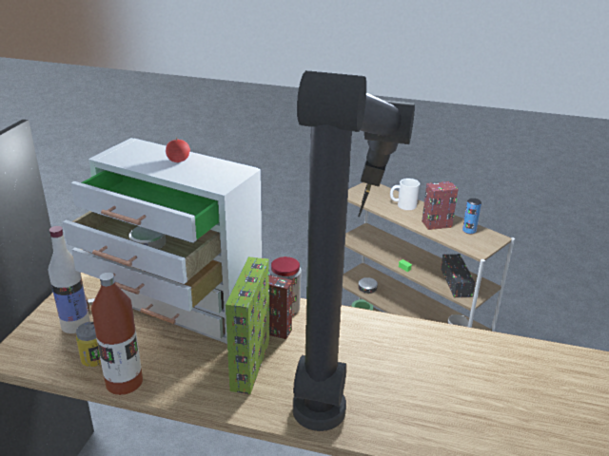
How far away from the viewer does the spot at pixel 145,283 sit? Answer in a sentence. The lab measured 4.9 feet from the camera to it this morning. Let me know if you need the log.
You said it's 4.9 feet.

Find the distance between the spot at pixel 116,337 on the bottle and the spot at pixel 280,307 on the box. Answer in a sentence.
It comes to 1.4 feet.

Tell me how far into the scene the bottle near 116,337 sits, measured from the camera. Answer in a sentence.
That's 4.6 feet.

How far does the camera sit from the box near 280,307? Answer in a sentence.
The camera is 5.3 feet from the box near 280,307.

